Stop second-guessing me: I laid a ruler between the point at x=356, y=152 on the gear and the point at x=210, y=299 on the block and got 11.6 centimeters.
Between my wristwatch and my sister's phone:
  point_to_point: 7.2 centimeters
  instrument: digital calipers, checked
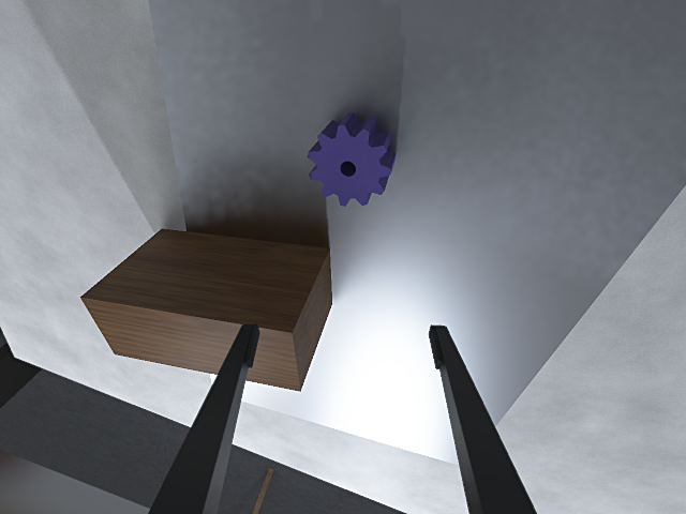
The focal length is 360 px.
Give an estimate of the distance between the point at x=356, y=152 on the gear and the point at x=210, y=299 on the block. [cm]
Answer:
11.6 cm
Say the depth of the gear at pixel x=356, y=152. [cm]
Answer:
18 cm
